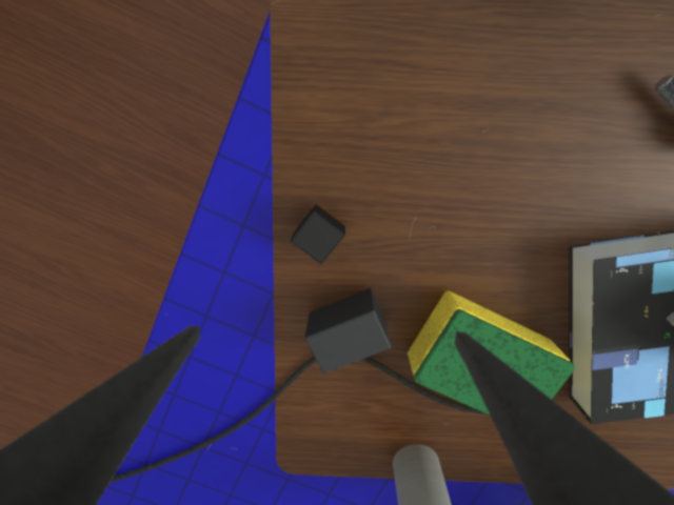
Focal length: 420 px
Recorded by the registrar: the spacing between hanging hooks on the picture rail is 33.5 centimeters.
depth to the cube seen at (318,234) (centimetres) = 26.4
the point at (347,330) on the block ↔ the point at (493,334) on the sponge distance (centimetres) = 9.4
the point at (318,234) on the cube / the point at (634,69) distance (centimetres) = 21.6
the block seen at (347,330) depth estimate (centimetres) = 26.9
